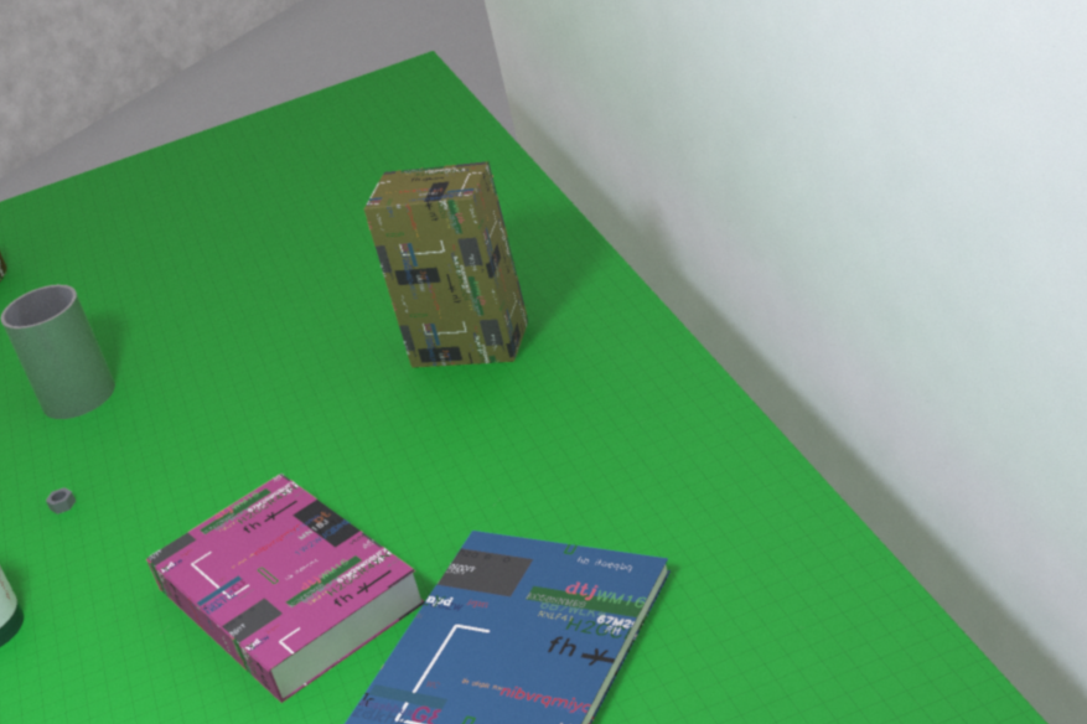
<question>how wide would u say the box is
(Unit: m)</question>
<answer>0.1</answer>
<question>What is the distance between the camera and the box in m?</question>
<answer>1.28</answer>
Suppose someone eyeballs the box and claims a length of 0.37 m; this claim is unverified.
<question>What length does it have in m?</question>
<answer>0.17</answer>
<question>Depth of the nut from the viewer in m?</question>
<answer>1.29</answer>
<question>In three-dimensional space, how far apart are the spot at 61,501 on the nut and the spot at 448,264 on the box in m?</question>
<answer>0.37</answer>
